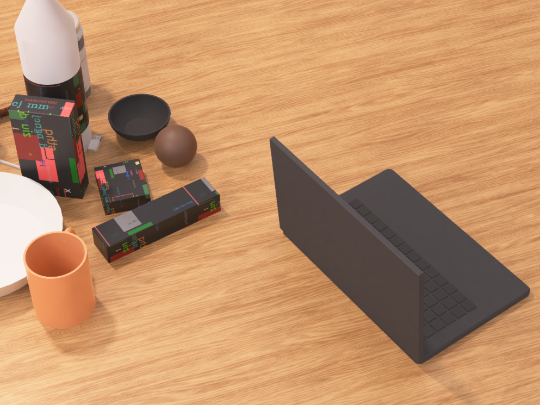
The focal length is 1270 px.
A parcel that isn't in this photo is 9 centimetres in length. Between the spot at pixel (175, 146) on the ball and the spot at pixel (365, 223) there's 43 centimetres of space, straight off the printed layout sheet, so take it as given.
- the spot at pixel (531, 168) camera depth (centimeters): 198
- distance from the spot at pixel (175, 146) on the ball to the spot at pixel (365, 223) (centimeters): 43
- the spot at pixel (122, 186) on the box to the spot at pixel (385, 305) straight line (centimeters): 47
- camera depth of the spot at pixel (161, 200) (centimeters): 189
